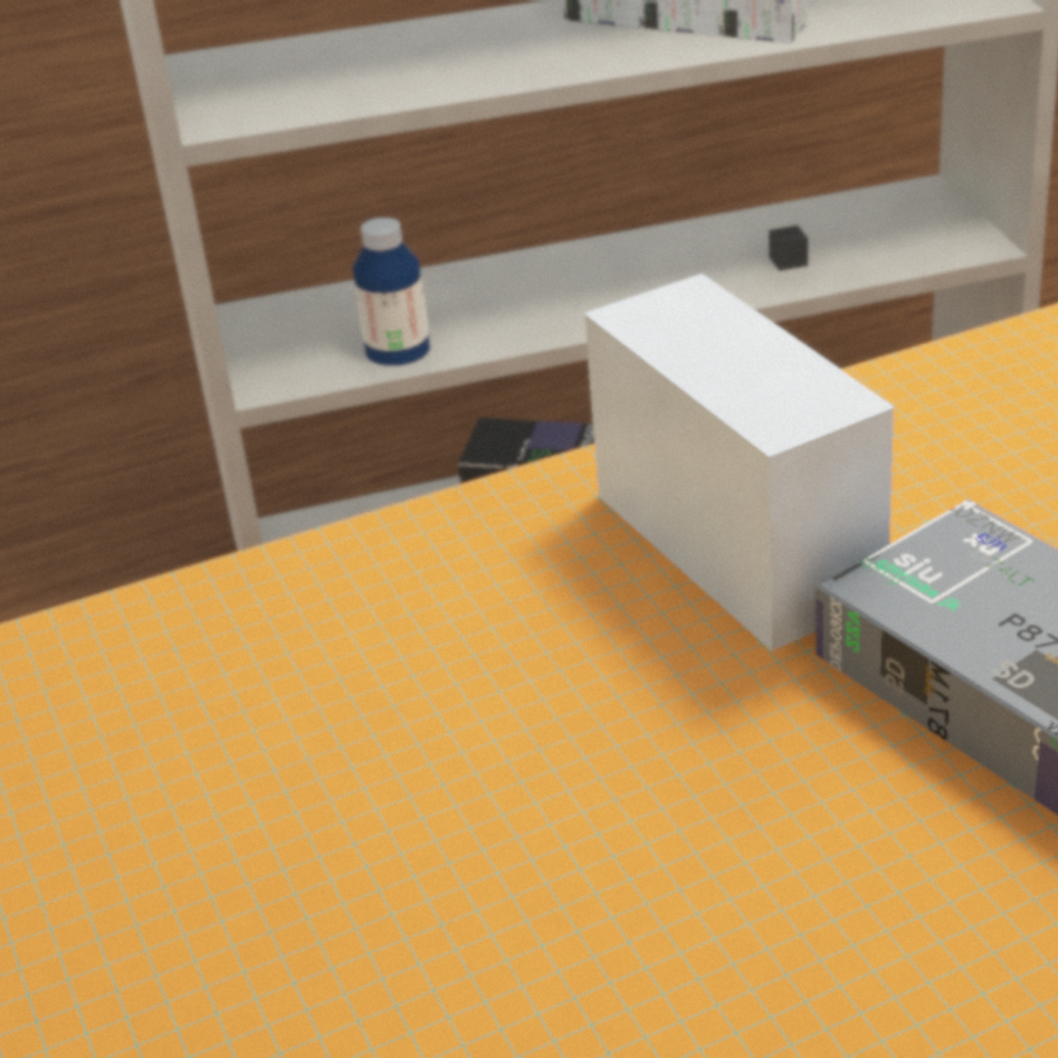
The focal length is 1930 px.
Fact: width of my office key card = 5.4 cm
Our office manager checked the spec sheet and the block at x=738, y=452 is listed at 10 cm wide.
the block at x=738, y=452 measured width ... 10 cm
